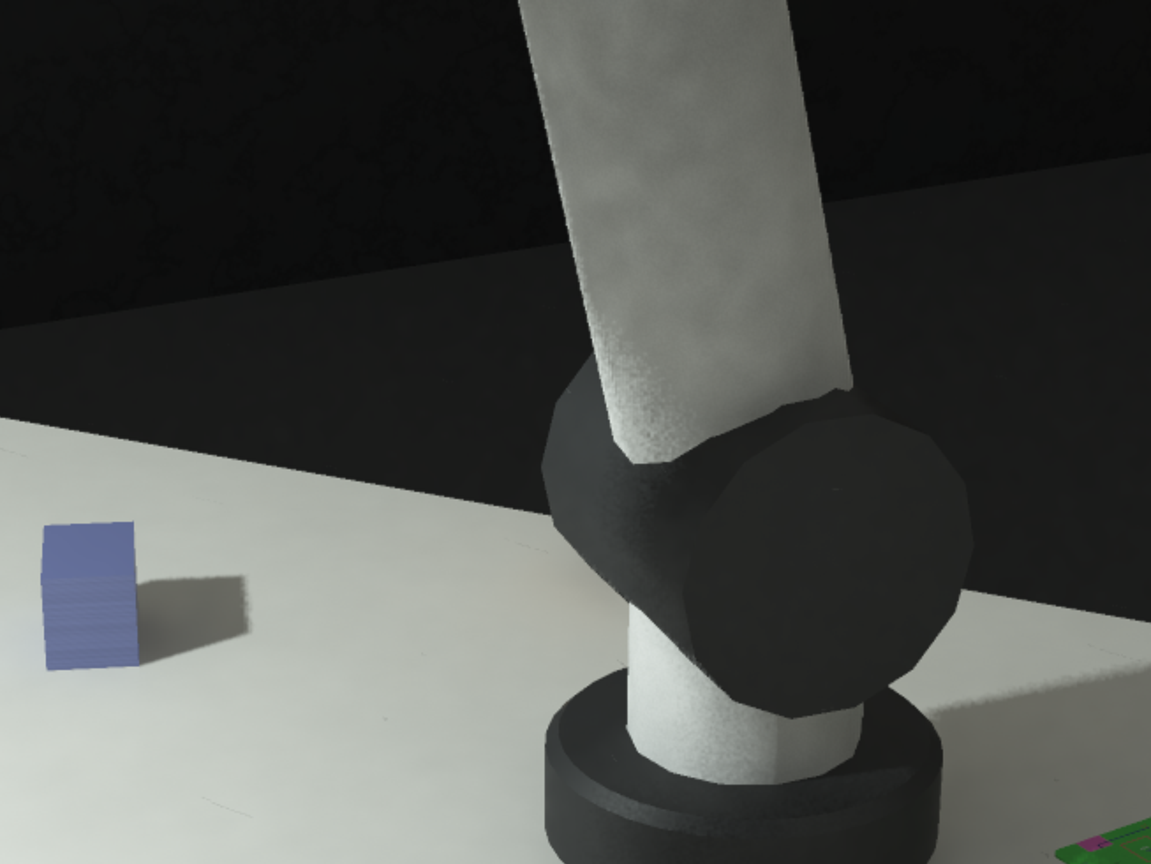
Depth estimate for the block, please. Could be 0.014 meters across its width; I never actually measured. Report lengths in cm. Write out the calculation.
True size ≈ 3.1 cm
Opposite edges: (43, 598), (136, 593)
Size in pixels = √((136 − 43)² + (598 − 593)²) = 93 px
Focal length ≈ 3070 px
Depth = focal length × true size / size in pixels = 3070 × 3.1 / 93 = 102.3 cm
